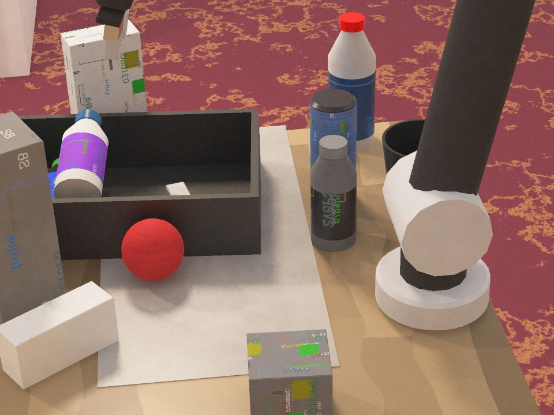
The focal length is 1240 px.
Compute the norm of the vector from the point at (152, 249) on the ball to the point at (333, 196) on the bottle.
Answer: ~0.7 feet.
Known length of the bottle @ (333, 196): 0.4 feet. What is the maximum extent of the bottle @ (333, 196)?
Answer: 0.4 feet.
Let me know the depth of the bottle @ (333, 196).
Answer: ~4 feet.
